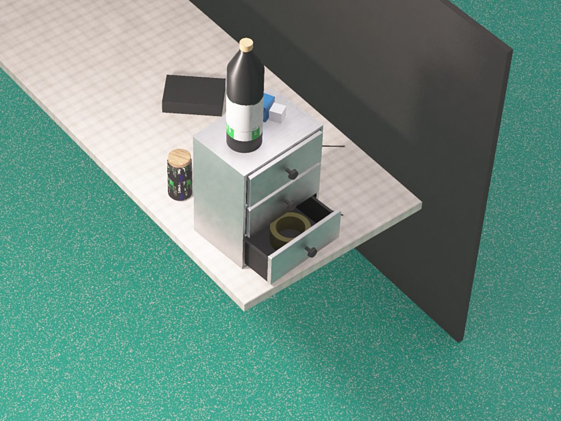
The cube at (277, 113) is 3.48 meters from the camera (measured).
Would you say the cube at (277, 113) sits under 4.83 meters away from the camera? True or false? true
